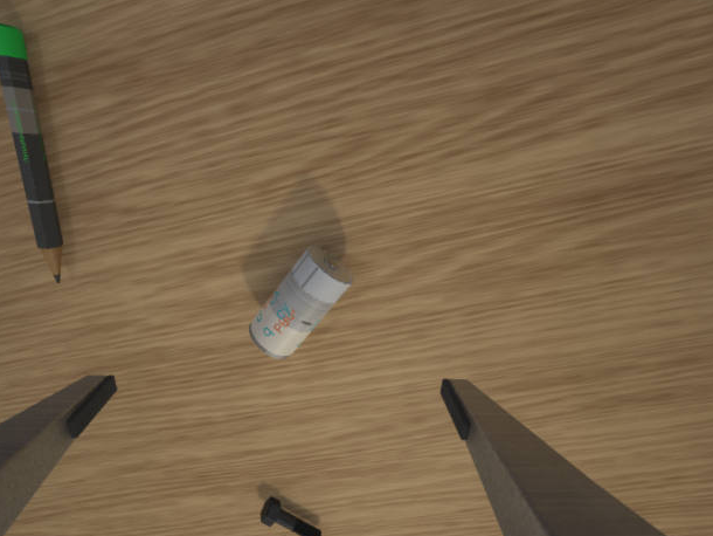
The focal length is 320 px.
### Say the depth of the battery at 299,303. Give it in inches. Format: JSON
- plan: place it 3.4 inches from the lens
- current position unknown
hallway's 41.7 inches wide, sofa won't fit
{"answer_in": 5.4}

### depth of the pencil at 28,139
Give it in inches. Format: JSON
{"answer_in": 4.9}

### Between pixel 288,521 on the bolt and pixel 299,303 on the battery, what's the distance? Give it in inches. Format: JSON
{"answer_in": 6.7}

